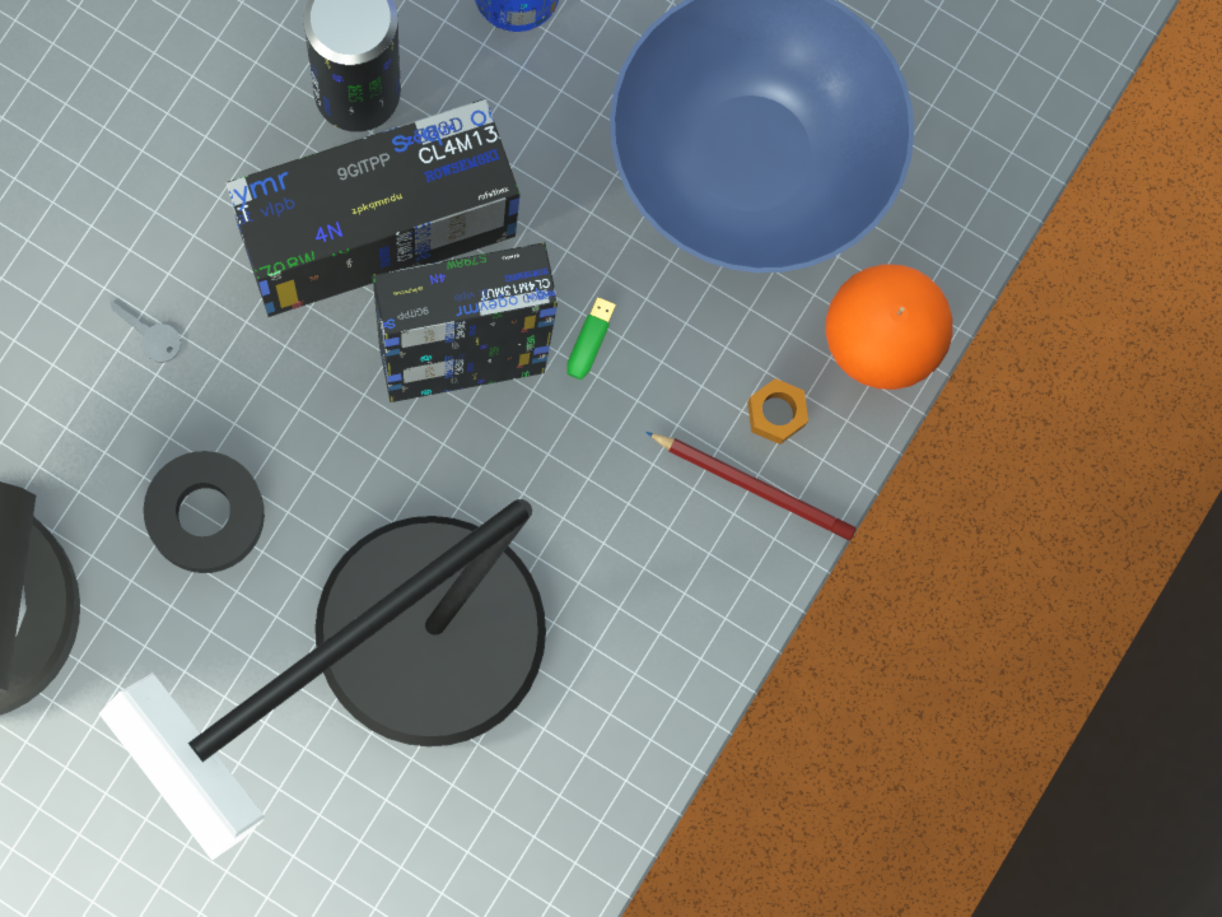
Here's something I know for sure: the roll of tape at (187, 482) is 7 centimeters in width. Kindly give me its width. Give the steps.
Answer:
True span ≈ 7.0 cm (from the question)
Answer: 7.0 cm
